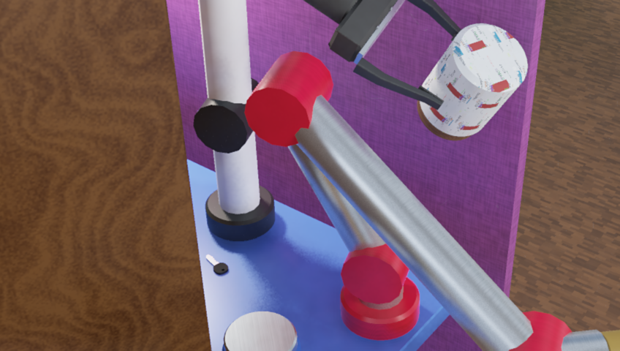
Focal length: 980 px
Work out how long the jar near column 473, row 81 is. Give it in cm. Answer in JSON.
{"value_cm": 15}
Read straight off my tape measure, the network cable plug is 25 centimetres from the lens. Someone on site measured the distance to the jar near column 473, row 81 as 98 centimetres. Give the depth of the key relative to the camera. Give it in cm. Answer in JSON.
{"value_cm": 119}
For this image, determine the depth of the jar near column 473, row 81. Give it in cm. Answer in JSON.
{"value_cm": 98}
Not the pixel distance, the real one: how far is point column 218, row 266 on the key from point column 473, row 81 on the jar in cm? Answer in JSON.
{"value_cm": 40}
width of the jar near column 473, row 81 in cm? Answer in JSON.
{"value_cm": 8}
